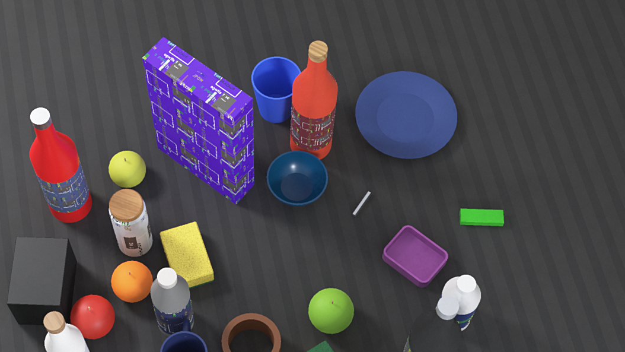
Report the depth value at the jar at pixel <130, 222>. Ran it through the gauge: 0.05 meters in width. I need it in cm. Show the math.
Physical size ≈ 5.0 cm (given)
Edges: (113, 227), (147, 218)
Size in pixels = √((147 - 113)² + (227 - 218)²) = 35 px
Focal length ≈ 1100 px
Distance = focal length · physical size / size in pixels = 1100 · 5.0 / 35 = 157.1 cm
